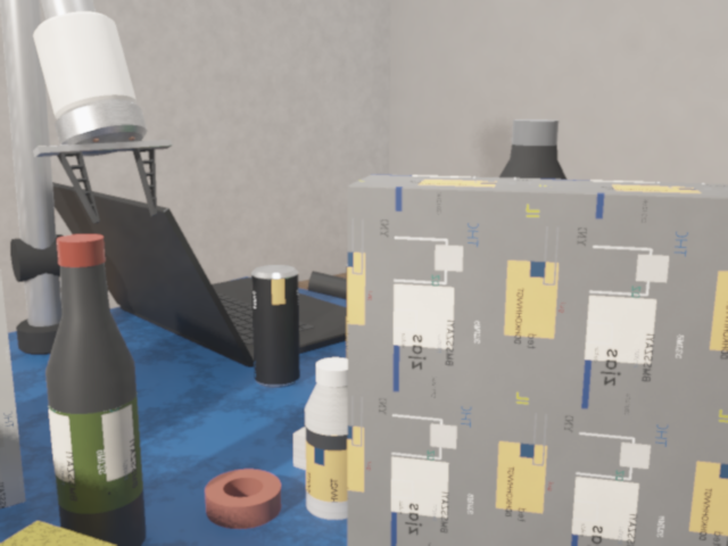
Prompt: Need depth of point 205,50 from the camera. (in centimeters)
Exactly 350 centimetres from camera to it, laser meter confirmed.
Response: 350 centimetres

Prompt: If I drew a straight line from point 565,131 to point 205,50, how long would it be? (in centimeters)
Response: 167.9 centimetres

